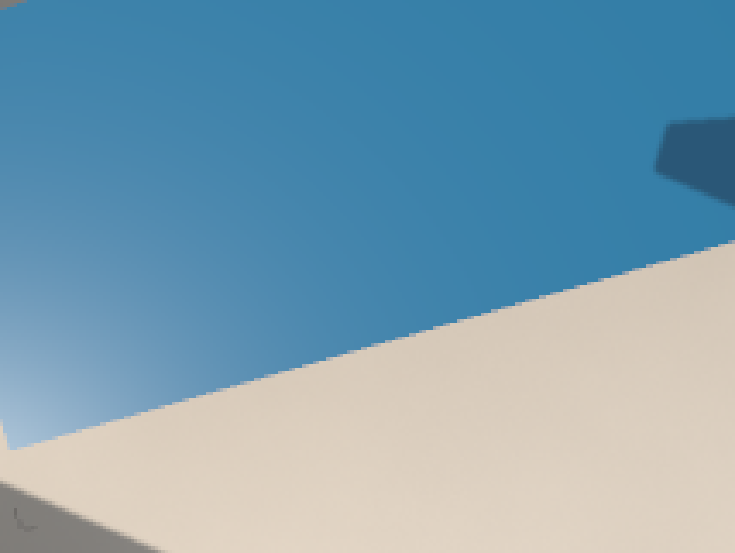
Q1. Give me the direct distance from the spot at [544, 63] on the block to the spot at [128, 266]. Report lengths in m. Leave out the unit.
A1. 0.063

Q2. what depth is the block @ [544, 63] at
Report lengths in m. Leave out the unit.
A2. 0.164

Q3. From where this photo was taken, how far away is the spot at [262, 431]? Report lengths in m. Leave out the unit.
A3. 0.205

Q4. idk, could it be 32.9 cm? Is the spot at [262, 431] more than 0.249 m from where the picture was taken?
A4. nope

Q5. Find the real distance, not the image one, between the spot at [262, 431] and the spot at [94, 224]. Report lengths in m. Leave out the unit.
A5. 0.047

